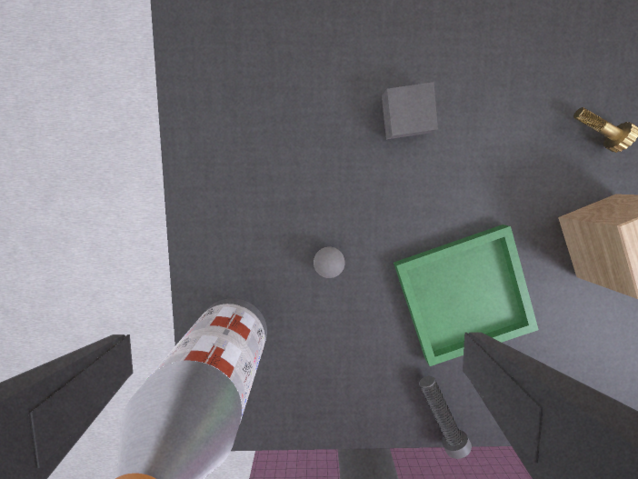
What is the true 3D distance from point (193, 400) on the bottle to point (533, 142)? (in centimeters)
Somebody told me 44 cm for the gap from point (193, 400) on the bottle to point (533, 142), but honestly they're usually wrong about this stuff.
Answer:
32.5 cm.
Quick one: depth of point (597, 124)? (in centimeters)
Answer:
28.8 cm.
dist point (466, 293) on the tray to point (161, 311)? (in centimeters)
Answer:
104.8 cm.
